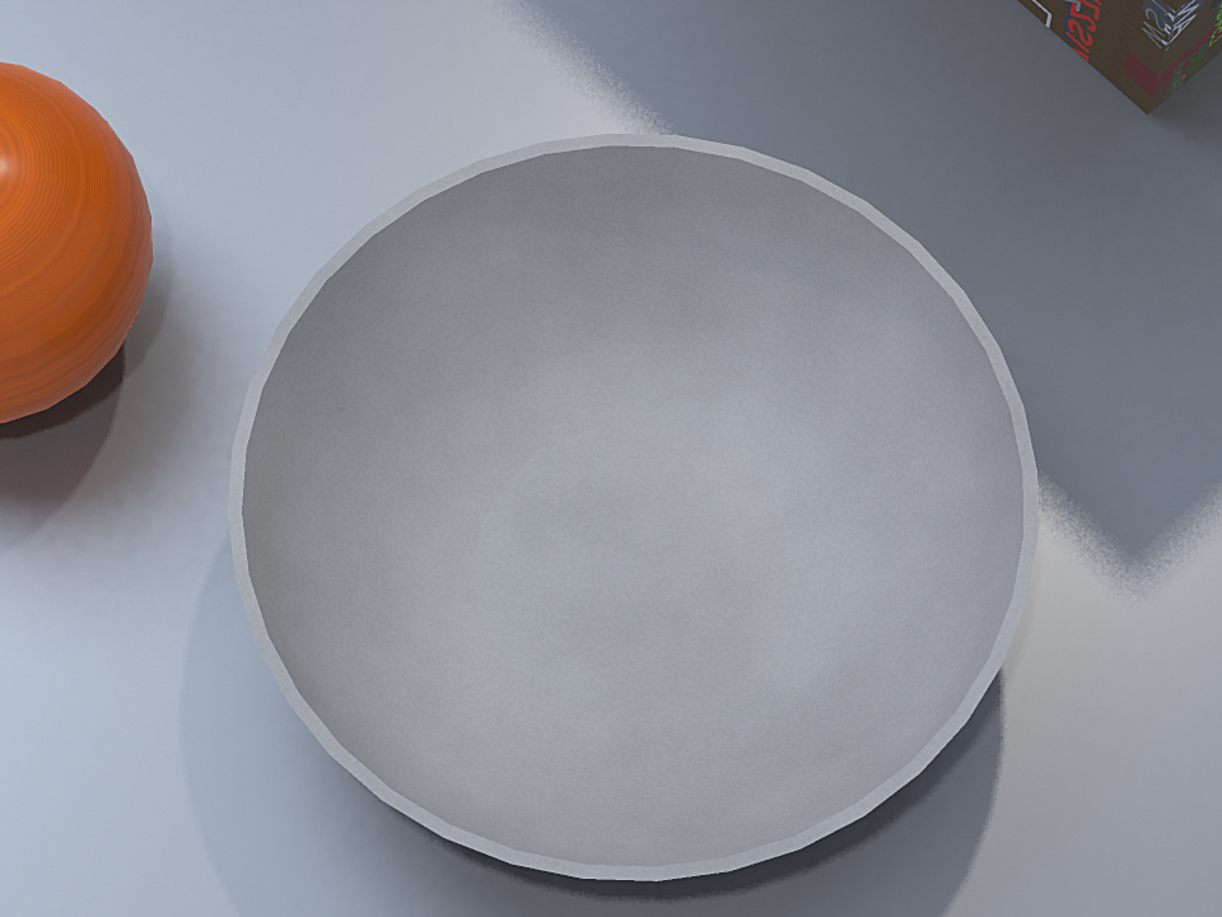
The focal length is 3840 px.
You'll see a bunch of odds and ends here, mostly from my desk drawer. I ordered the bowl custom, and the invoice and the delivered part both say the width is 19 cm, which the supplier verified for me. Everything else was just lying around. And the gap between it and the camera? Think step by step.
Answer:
Actual span ~ 19.0 cm (given)
Edges: (228, 507), (1036, 507)
Span in pixels = 1036 - 228 = 808 px
Depth = focal length * actual span / span in pixels = 3840 * 19.0 / 808 = 90.3 cm
